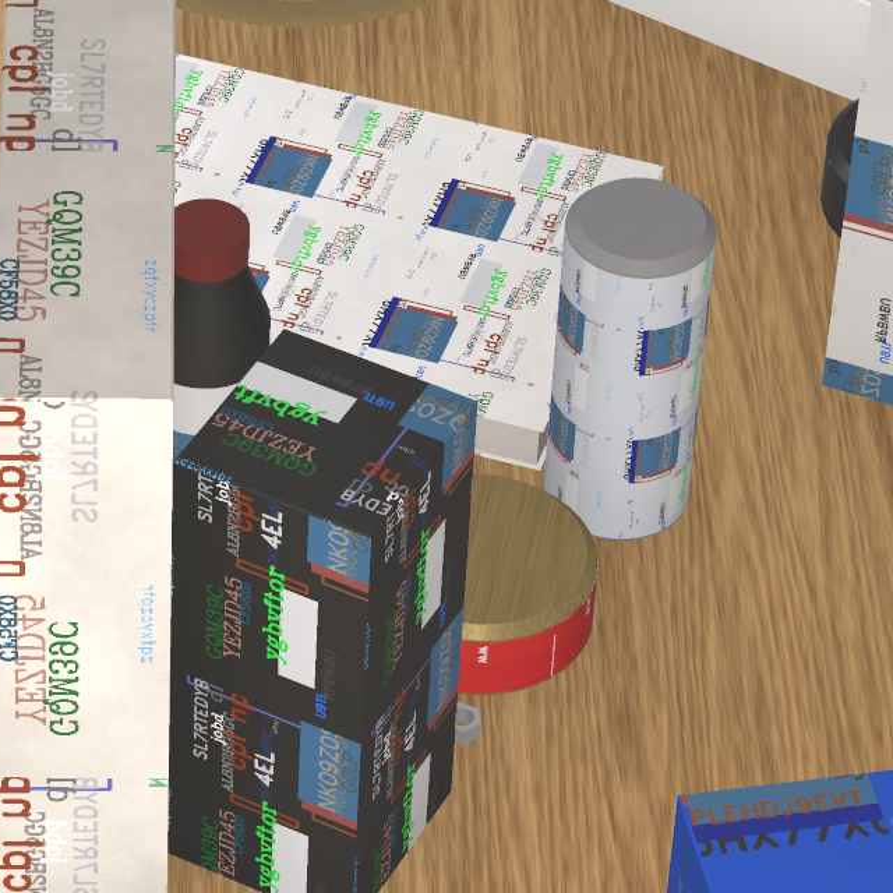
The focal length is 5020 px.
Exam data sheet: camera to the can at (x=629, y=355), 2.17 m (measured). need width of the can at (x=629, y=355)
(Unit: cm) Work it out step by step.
Depth = 217.0 cm (from the question)
Edge pixels: (554, 351), (702, 366)
Apparent size = sqrt((702 - 554)^2 + (366 - 351)^2) = 149 px
True size = depth * apparent size / focal length = 217.0 * 149 / 5020 = 6.4 cm
